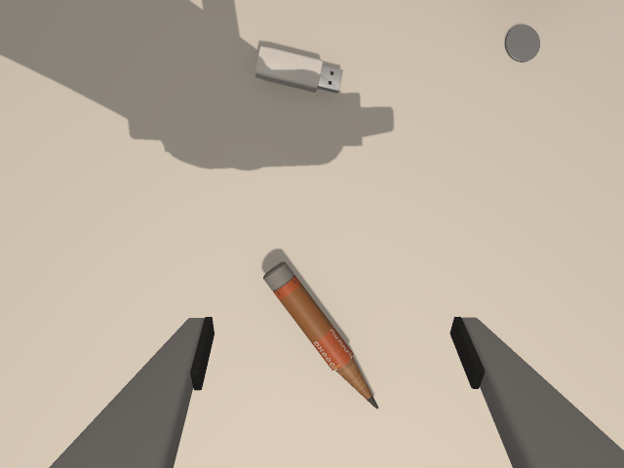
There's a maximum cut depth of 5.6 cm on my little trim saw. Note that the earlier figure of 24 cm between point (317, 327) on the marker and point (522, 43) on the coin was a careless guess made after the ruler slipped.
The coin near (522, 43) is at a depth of 25.2 cm.
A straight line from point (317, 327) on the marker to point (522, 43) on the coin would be 20.2 cm long.
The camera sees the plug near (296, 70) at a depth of 23.1 cm.
